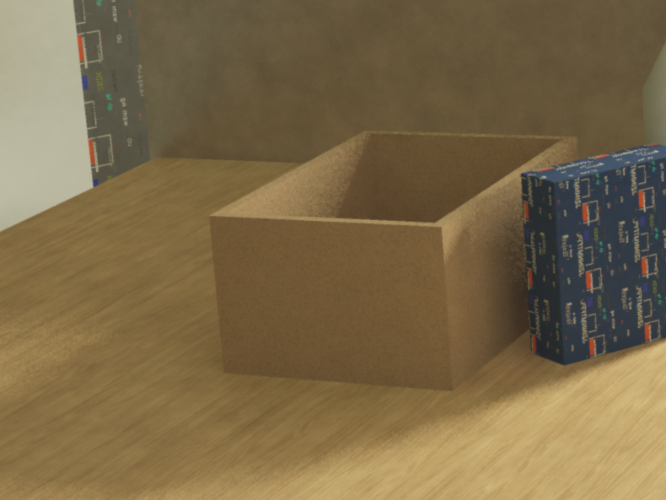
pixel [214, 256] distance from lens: 8 feet
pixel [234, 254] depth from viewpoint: 8 feet
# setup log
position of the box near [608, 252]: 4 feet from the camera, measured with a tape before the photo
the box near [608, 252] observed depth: 4 feet
